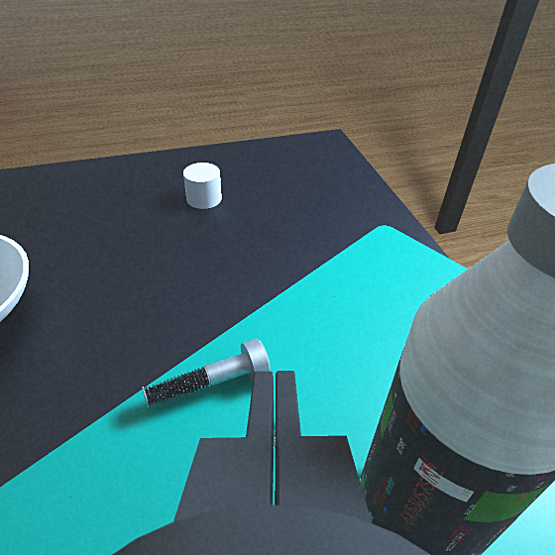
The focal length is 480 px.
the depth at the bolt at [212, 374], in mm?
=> That's 255 millimetres.
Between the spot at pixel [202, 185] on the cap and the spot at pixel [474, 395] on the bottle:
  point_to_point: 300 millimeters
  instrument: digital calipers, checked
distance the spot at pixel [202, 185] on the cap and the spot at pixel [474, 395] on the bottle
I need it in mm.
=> It comes to 300 millimetres.
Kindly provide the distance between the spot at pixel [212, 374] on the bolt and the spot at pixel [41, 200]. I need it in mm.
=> 245 millimetres
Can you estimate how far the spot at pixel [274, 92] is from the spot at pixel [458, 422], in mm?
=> I get 2655 millimetres.
